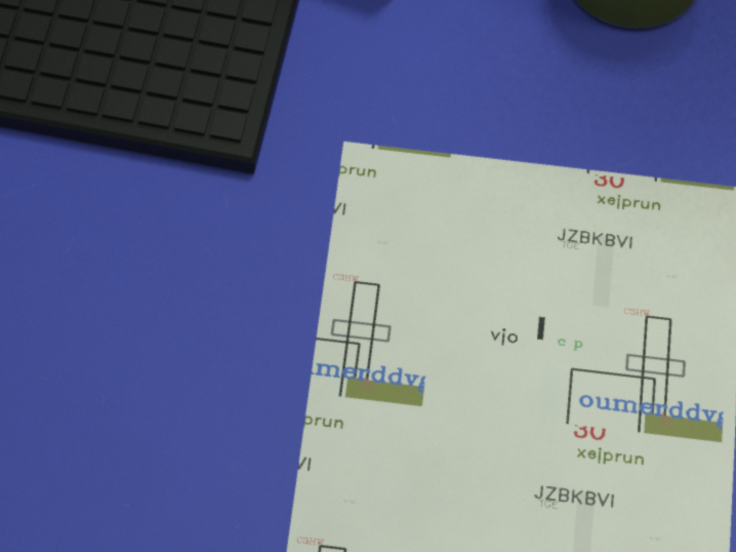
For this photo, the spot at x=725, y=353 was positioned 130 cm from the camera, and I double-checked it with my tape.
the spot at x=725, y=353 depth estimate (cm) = 130
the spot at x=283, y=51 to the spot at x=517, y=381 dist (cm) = 21
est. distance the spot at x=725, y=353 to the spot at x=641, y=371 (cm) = 4
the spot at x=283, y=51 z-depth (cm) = 136
